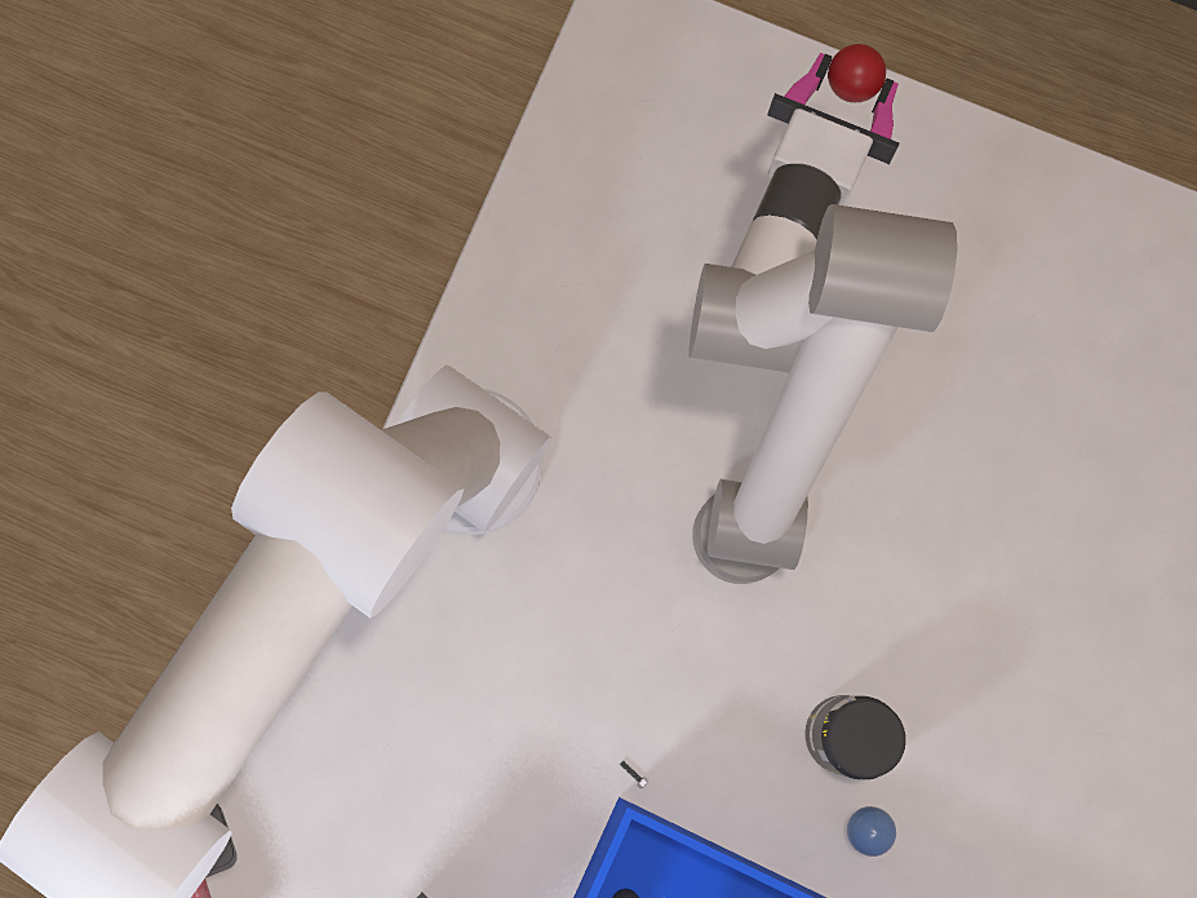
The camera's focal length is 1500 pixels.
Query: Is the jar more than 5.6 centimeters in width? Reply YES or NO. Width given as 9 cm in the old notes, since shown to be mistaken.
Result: YES
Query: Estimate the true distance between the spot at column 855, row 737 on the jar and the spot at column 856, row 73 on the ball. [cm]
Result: approx. 54.2 centimeters
